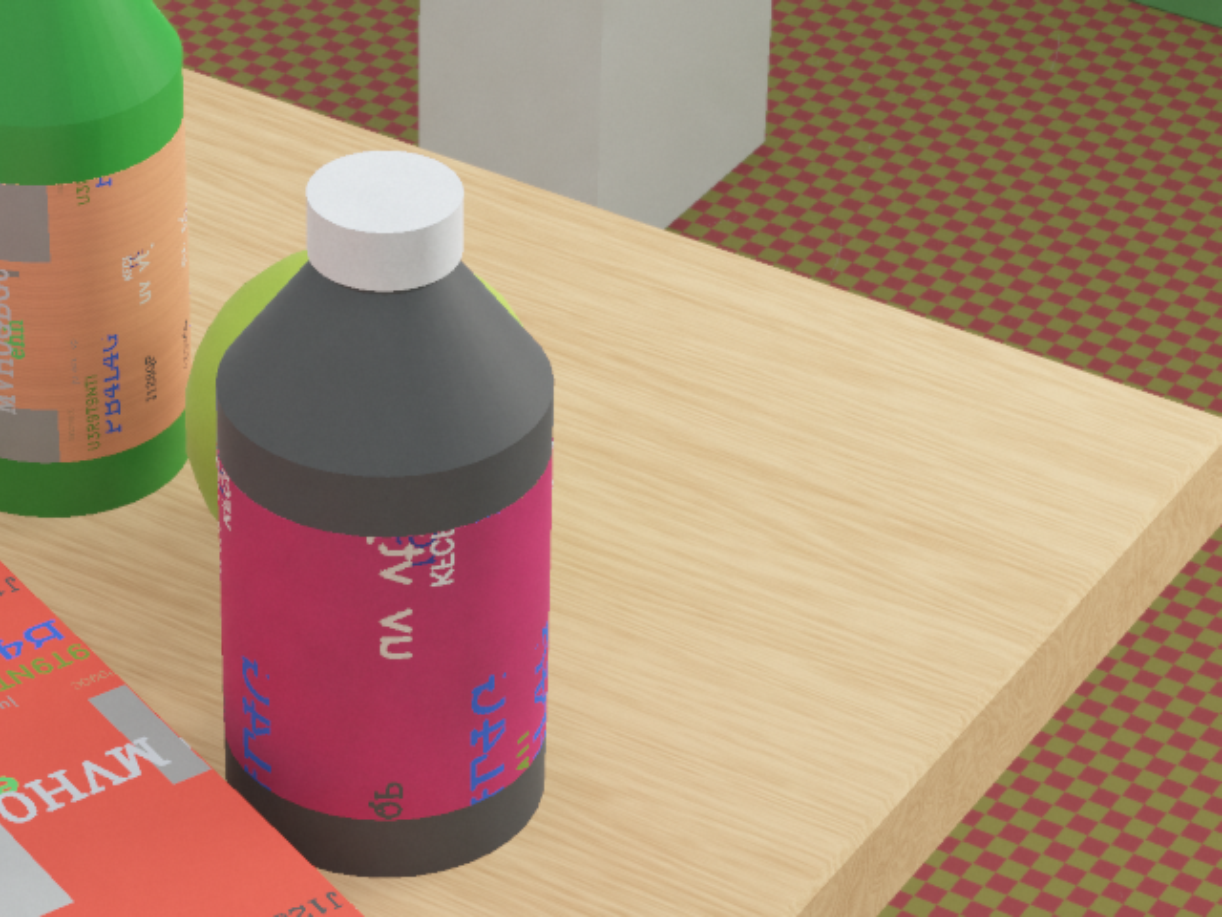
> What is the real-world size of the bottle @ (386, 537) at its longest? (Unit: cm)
15 cm or so.
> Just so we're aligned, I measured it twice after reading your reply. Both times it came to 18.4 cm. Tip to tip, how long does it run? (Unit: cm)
18.4 cm, as you mentioned.
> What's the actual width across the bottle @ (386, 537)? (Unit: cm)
8 cm
